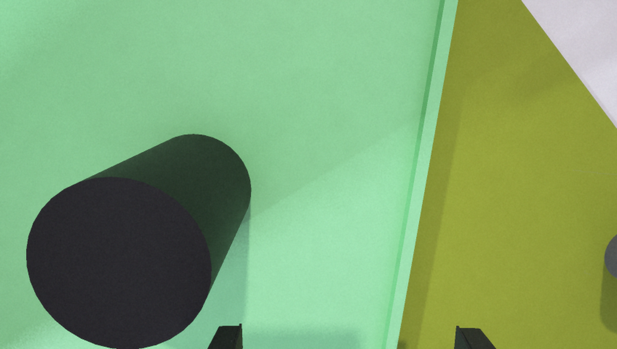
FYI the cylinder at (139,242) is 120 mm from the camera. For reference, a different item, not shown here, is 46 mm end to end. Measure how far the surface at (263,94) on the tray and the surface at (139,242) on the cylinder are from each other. It comes to 94 mm.
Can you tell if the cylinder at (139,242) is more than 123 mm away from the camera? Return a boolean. False
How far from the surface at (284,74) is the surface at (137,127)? I get 67 mm.
